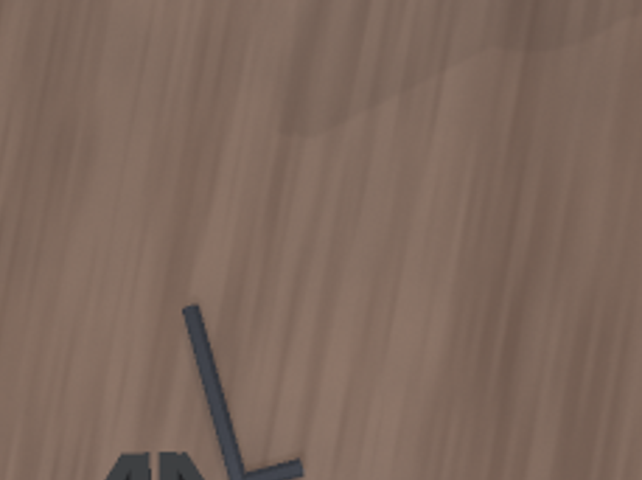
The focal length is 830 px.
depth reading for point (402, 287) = 214mm
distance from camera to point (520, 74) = 222mm
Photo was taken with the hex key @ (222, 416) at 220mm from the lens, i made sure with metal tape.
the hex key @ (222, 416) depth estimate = 220mm
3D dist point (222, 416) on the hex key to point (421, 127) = 95mm
